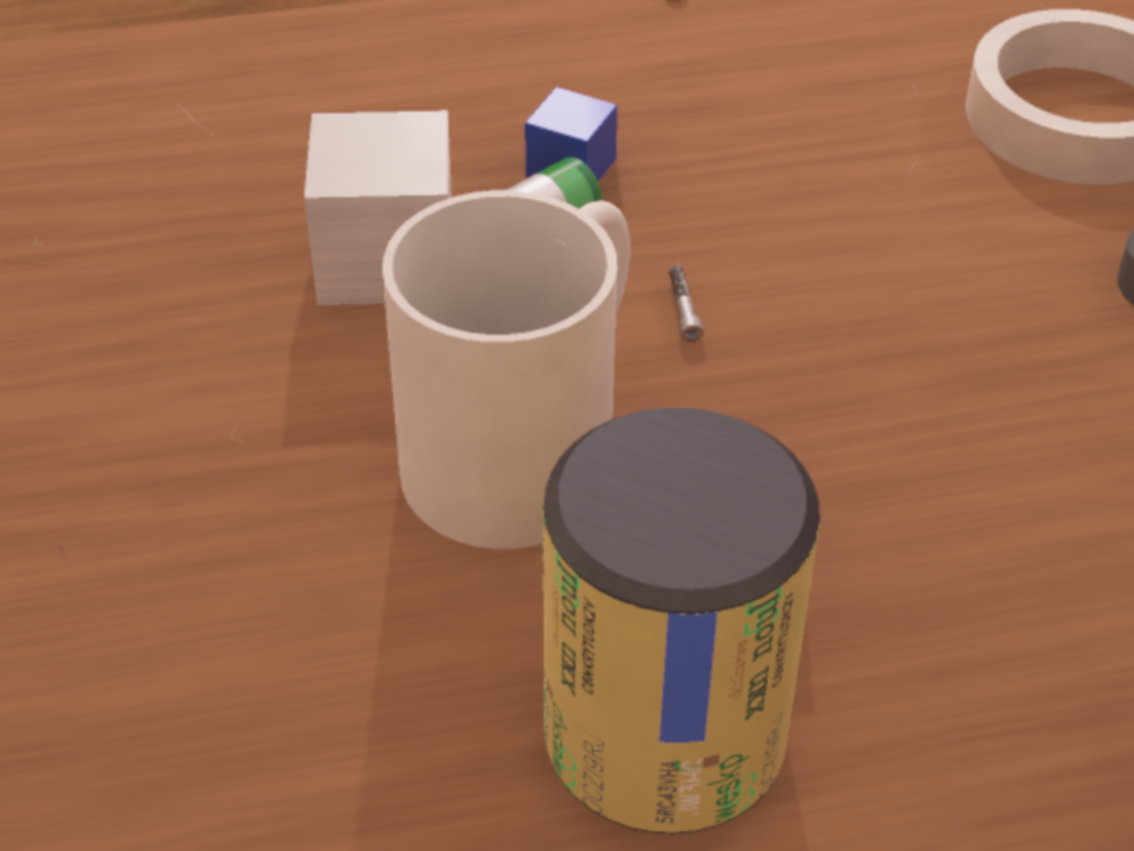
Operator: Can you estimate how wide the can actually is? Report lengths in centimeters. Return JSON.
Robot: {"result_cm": 7.1}
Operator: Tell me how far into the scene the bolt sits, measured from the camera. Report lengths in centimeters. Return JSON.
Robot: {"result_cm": 70.2}
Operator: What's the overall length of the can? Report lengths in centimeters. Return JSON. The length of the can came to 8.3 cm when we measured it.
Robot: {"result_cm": 8.3}
